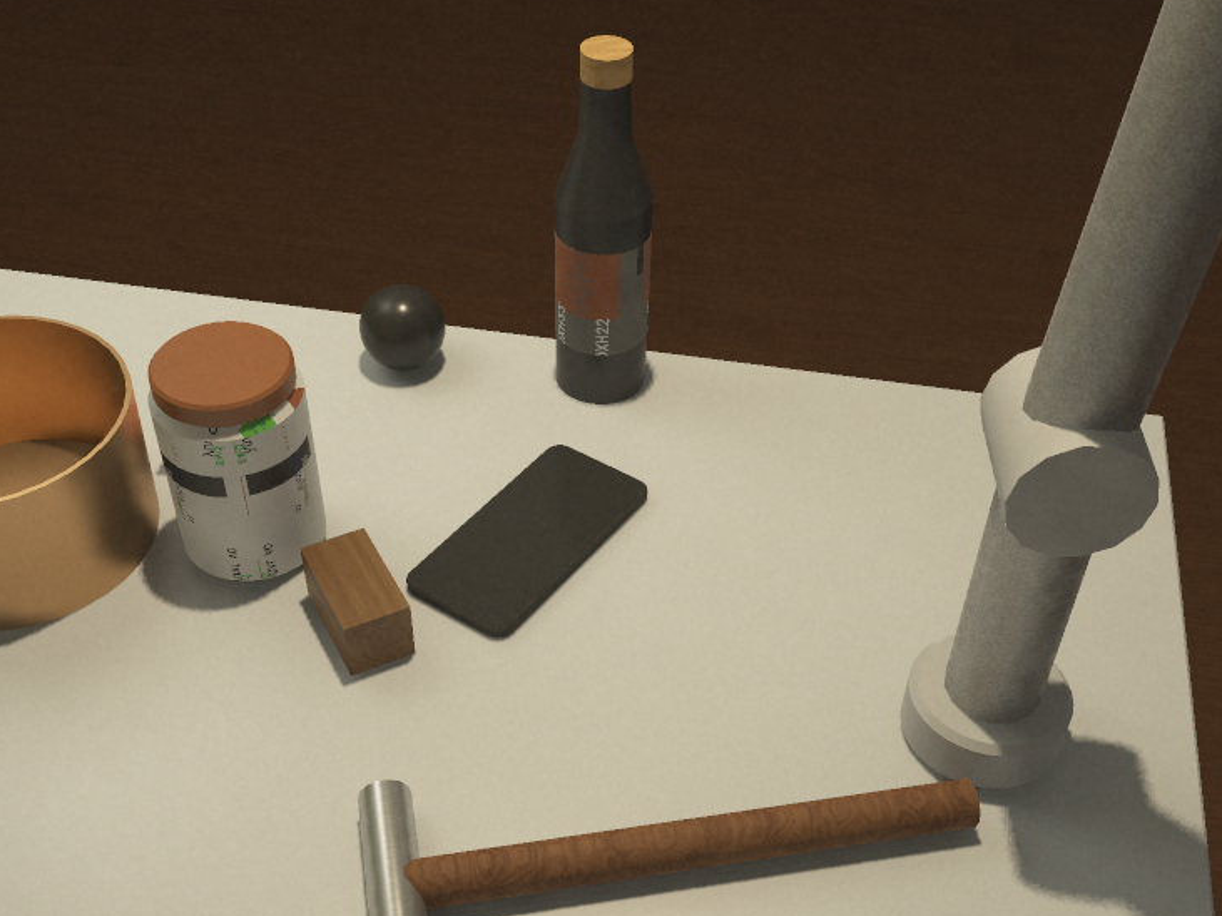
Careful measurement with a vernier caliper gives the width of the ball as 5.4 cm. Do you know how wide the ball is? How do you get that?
Physical size ≈ 5.4 cm (as stated)
So the width is 5.4 cm.
